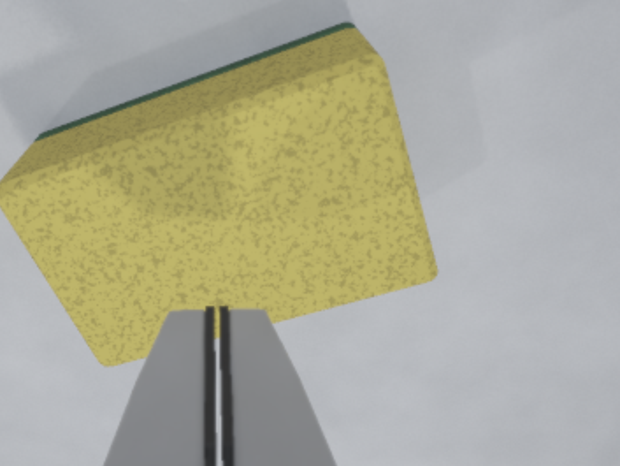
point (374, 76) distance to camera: 0.115 meters
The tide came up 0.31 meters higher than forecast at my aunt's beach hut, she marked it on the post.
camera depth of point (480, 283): 0.193 meters
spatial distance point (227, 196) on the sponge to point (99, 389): 0.118 meters
